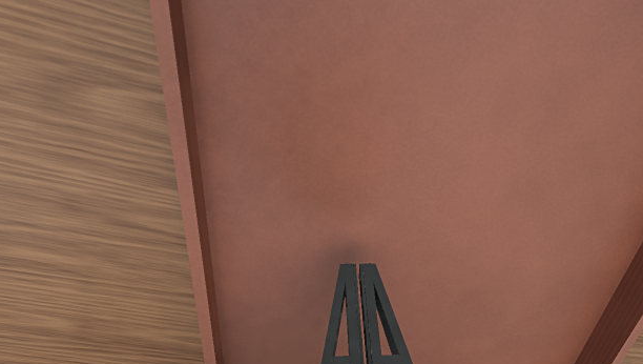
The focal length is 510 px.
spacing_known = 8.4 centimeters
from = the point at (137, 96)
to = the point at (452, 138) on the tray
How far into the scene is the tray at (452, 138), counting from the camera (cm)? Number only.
13.9
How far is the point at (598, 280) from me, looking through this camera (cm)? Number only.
18.1
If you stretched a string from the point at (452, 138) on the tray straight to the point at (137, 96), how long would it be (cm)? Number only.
8.4
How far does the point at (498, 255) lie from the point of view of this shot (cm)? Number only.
16.9
